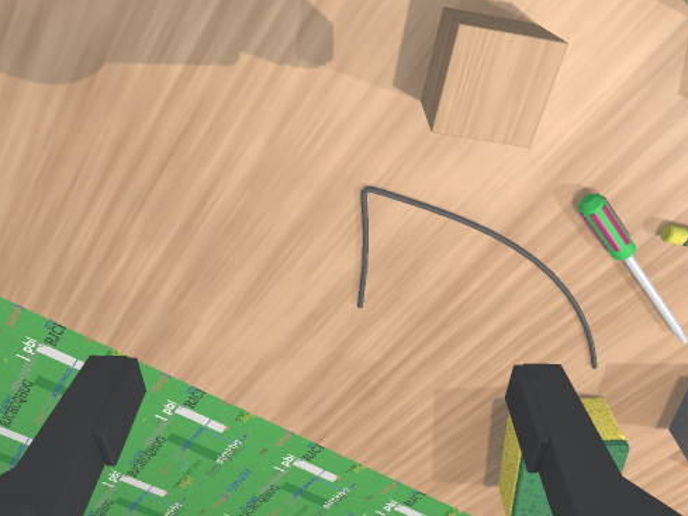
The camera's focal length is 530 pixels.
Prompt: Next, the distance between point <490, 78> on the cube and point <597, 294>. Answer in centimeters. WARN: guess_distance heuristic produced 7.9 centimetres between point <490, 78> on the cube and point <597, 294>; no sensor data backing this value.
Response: 15.8 cm.

